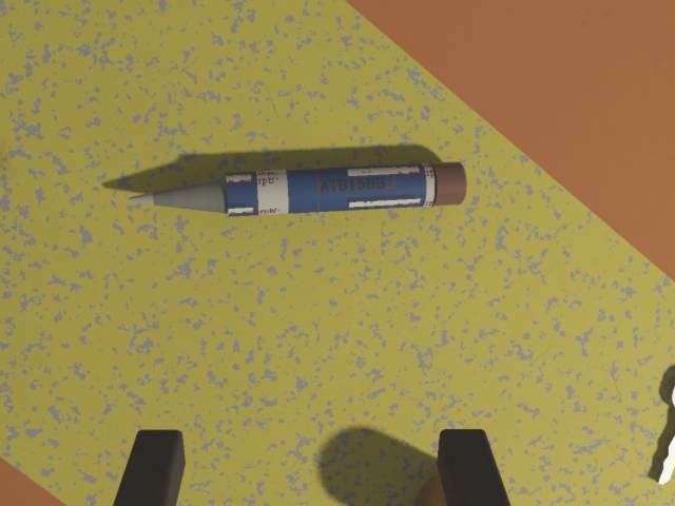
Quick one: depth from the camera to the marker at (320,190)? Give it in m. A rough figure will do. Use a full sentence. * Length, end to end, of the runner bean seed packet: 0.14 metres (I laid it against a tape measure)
The distance from the camera to the marker at (320,190) is 0.28 metres.

